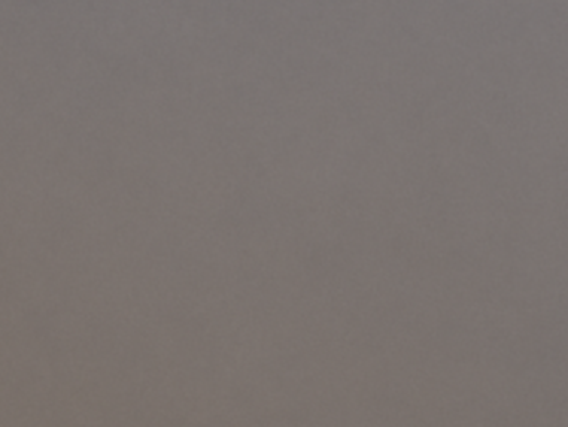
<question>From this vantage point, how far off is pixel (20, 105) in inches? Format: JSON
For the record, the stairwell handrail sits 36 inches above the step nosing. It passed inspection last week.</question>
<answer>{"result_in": 10.6}</answer>
